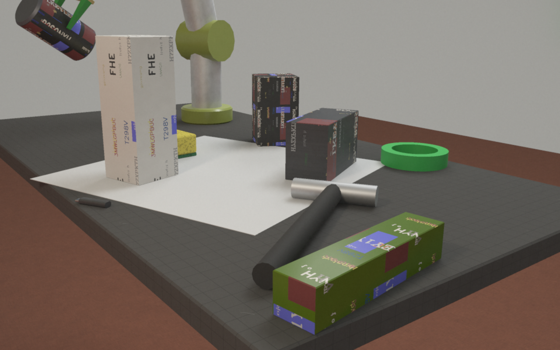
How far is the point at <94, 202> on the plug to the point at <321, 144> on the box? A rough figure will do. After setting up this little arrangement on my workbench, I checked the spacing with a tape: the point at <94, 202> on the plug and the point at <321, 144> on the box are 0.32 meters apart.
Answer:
0.32 meters
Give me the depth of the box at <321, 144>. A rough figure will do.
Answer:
0.79 meters
